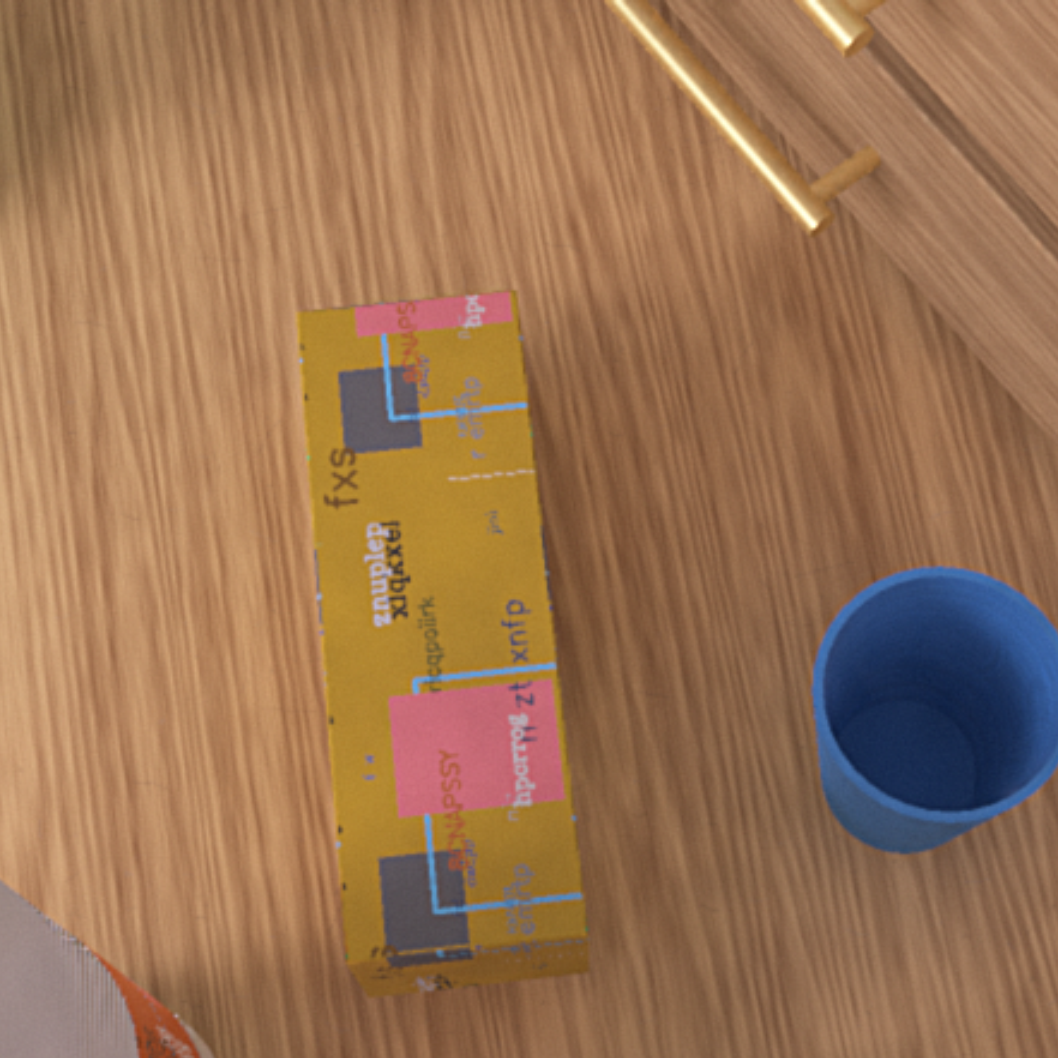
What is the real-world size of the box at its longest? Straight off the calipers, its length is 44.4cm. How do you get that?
Physical span ≈ 44.4 cm (your figure)
There's nothing to calculate: the length is 44.4 cm.
